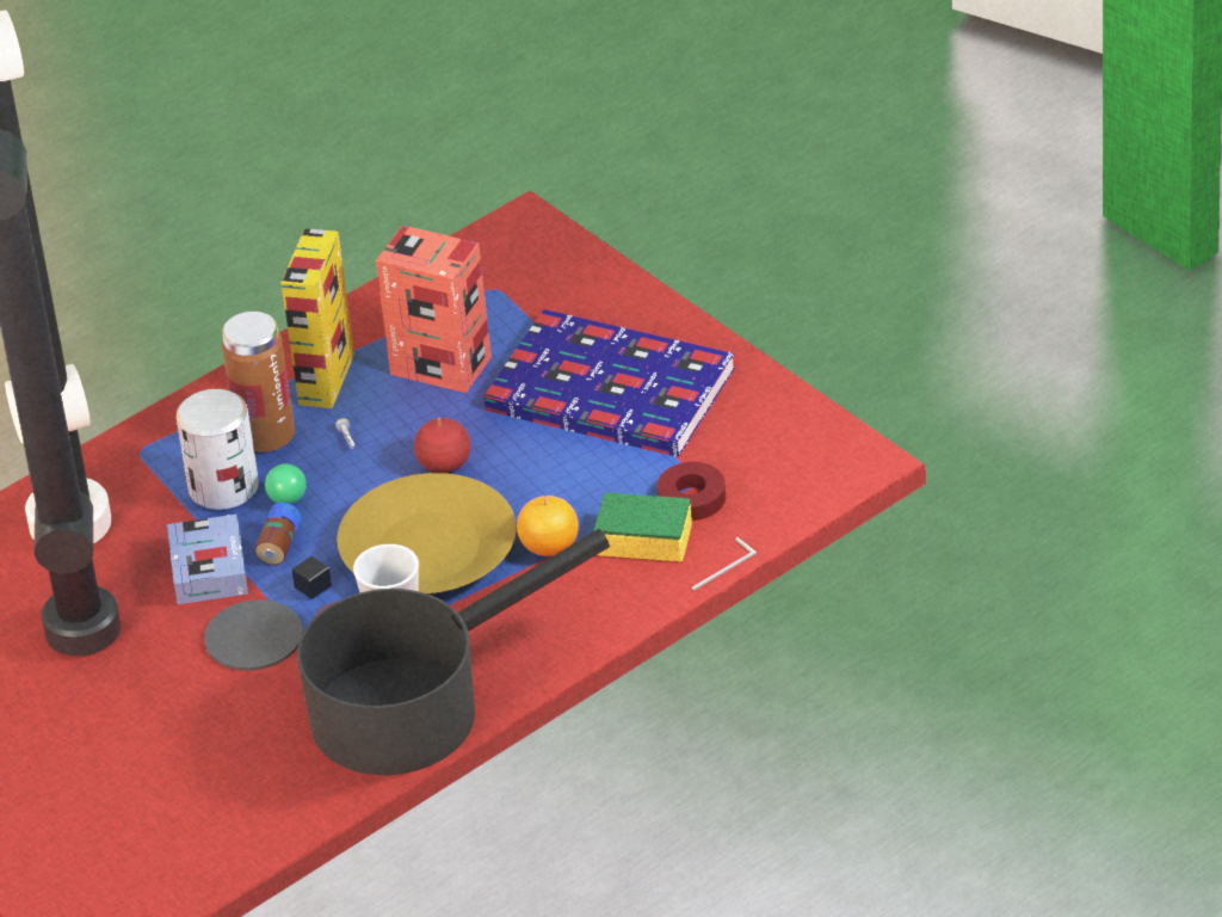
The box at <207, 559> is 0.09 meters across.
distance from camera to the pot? About 6.2 meters.
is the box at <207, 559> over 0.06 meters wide Yes.
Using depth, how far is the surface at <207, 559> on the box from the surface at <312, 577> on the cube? About 0.14 meters.
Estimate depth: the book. About 6.57 meters.
